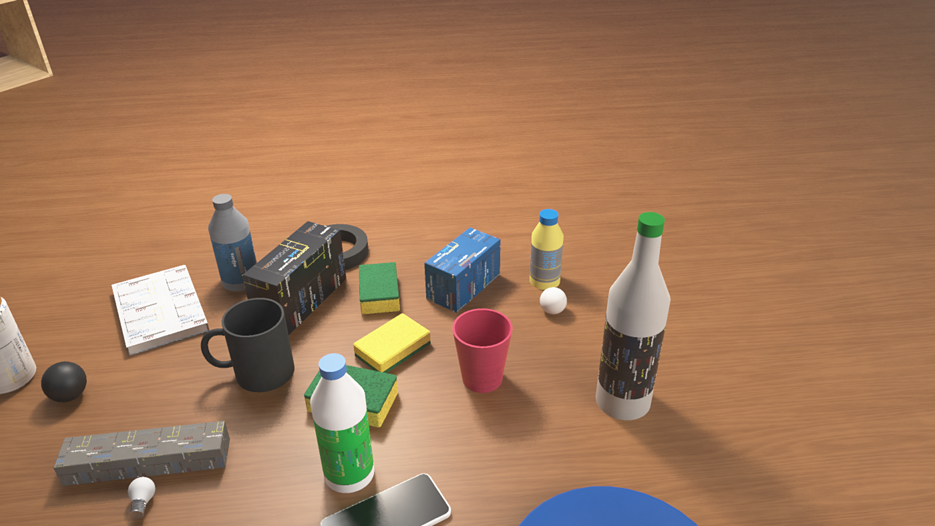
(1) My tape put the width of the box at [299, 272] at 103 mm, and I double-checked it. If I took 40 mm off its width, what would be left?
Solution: 63 mm.
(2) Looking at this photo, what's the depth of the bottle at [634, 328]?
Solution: 826 mm.
